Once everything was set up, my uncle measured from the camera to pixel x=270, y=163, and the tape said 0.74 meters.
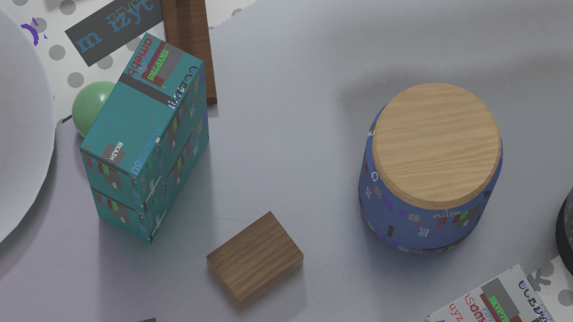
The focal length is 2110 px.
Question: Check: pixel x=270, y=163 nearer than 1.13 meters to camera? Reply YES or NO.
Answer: YES

